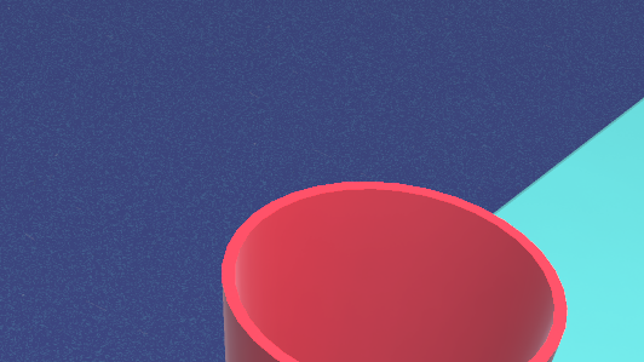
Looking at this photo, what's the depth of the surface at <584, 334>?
Close to 67.5 centimetres.
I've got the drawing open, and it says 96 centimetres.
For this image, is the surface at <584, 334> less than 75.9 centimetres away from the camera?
no
